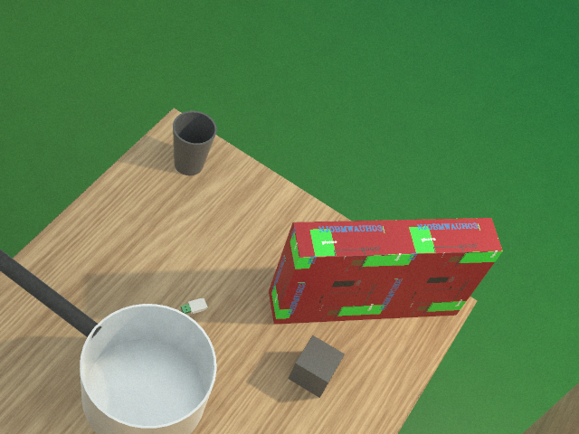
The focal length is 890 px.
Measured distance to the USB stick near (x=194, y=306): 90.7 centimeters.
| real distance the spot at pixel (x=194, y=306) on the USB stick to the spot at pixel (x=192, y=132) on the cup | 21 centimeters |
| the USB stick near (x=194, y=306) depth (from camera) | 90.7 centimeters |
